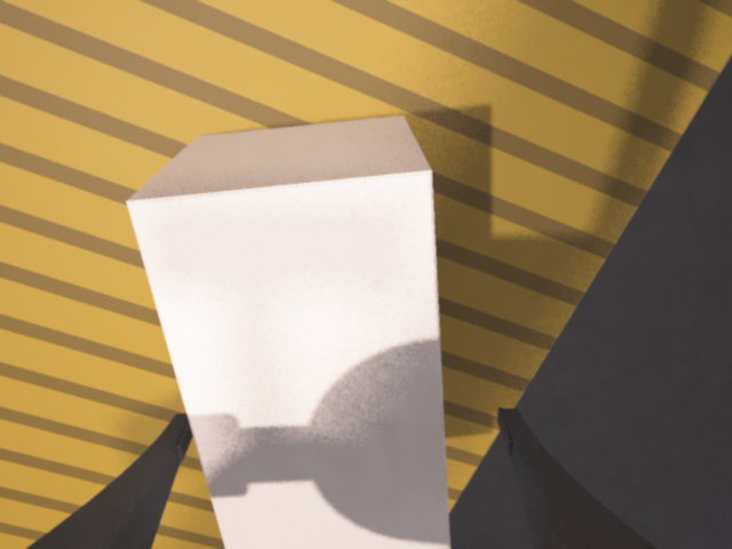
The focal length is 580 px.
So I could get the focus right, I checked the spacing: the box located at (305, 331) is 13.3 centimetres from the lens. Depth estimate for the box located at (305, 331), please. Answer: 13.3 centimetres
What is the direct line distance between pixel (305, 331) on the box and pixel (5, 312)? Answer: 12.9 centimetres
